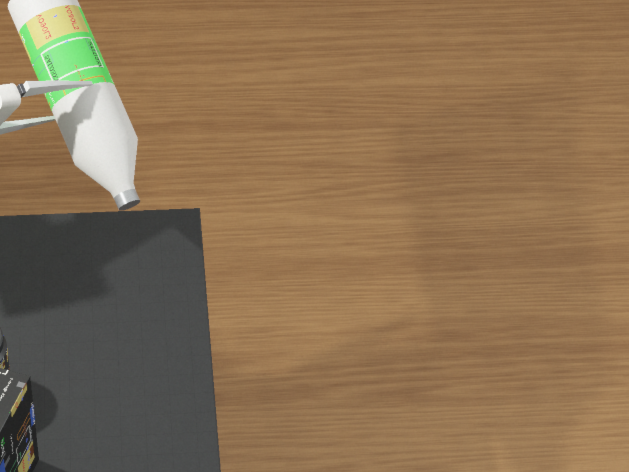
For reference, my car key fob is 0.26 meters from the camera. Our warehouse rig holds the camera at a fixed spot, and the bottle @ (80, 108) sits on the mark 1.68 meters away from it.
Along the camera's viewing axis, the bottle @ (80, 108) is 1.68 meters out.
